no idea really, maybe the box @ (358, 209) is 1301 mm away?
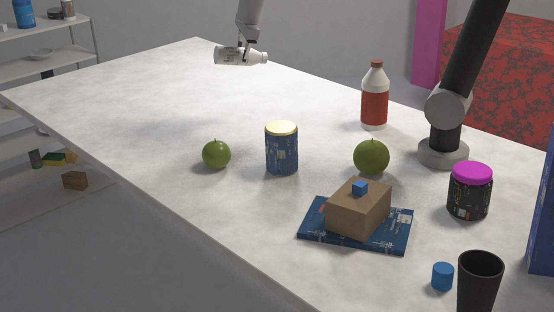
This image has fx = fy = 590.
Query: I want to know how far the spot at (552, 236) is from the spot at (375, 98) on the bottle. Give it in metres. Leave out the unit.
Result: 0.616
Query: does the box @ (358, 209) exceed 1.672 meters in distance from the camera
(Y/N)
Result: N.
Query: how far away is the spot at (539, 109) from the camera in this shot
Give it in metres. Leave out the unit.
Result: 2.788
